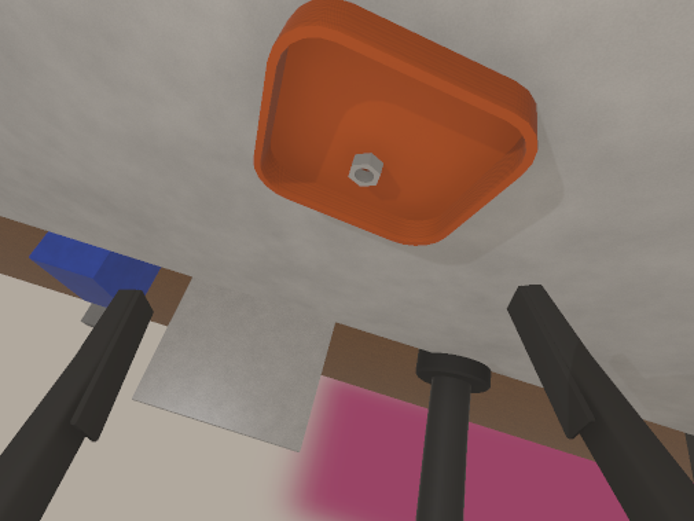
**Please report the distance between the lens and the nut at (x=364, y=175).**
8 in.

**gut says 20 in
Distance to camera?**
8 in.

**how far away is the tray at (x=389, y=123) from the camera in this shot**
6.8 in.

